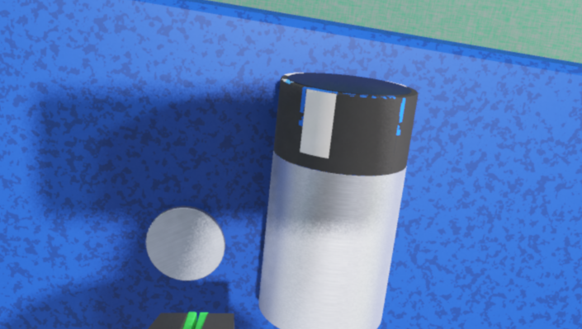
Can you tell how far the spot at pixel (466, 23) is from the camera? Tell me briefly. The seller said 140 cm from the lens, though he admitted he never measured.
Approximately 106.2 cm.

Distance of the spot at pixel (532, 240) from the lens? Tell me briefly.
Its depth is about 18 cm.

